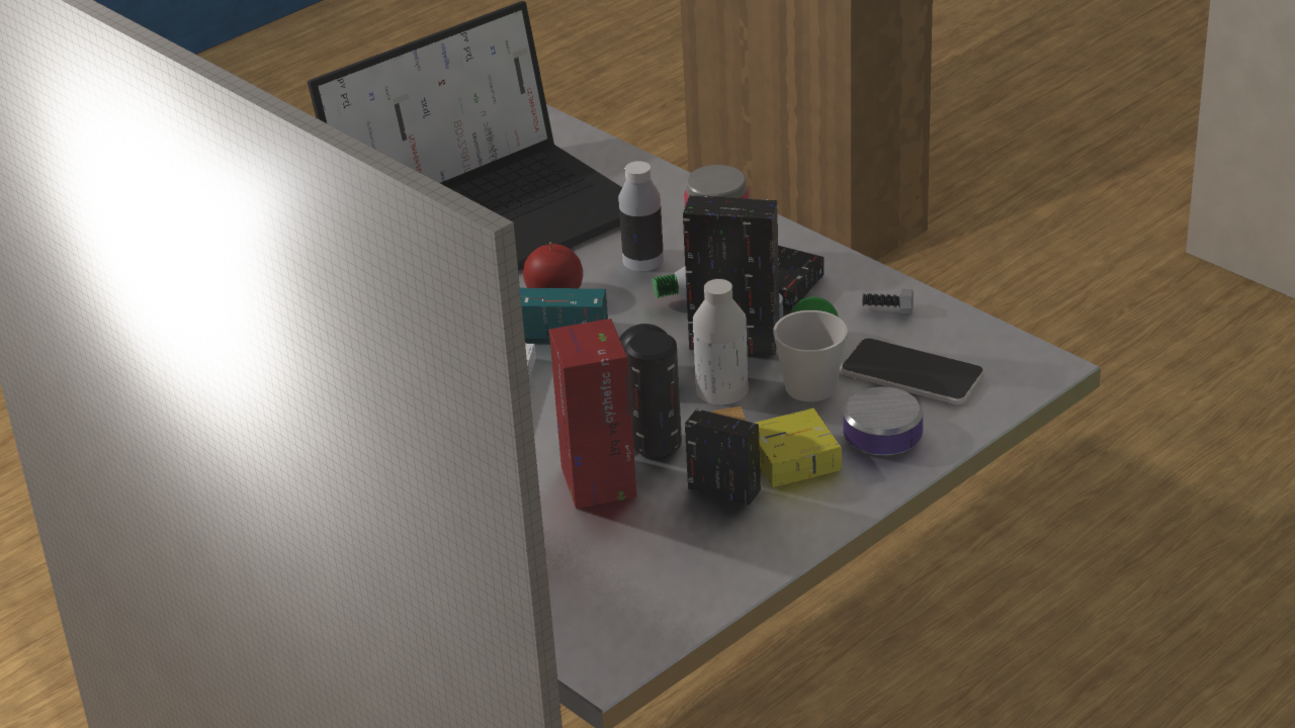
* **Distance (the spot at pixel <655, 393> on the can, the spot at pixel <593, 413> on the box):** 0.1 metres
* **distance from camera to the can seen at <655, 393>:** 2.4 metres
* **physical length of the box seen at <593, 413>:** 0.2 metres
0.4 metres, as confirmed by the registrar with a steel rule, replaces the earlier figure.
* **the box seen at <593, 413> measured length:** 0.4 metres
